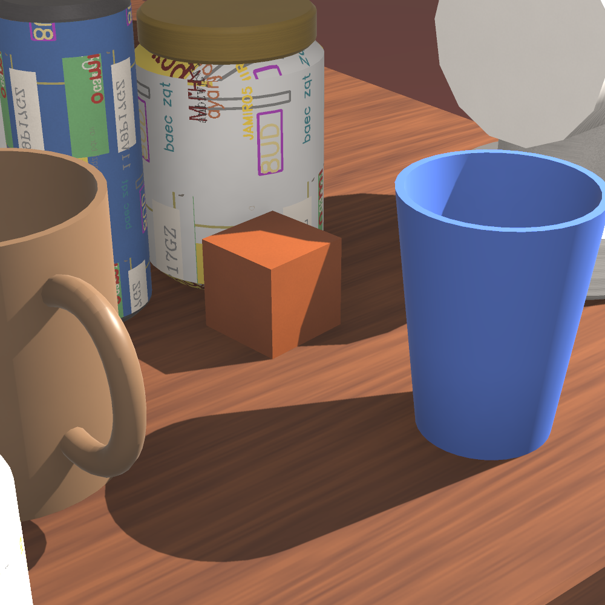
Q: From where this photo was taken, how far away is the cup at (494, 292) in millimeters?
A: 360
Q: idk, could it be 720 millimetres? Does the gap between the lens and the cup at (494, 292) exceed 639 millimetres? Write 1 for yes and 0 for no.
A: 0
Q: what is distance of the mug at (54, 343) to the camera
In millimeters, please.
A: 350
